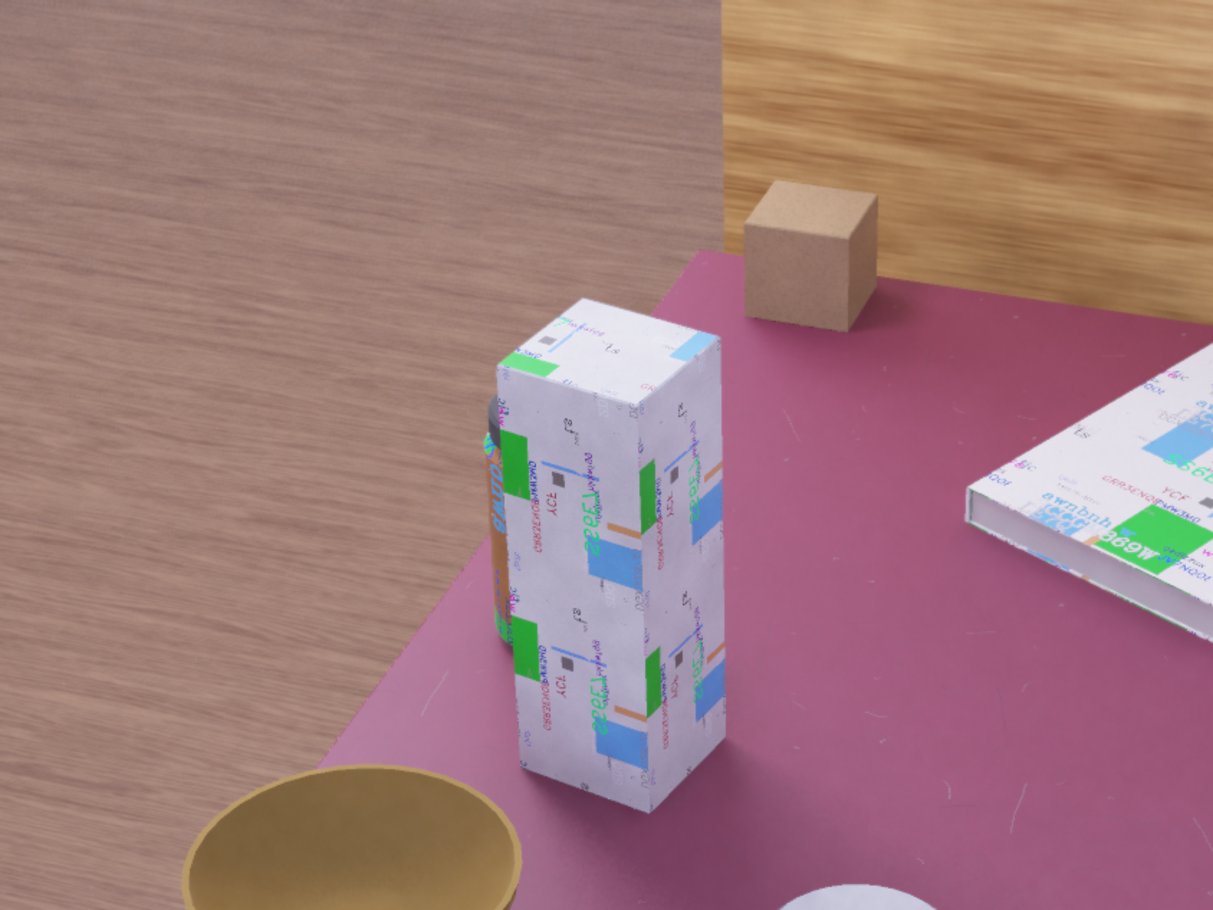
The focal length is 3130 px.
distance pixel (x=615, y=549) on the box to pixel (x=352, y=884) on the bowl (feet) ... 0.6
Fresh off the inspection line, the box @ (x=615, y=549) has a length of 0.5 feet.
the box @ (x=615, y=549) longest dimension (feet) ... 0.5
